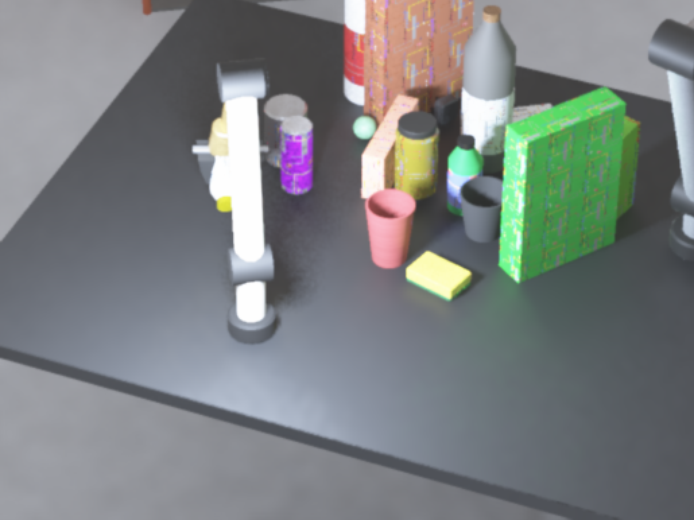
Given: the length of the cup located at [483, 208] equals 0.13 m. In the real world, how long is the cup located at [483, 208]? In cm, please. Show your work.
Real span ~ 13.0 cm (from the question)
Answer: 13.0 cm
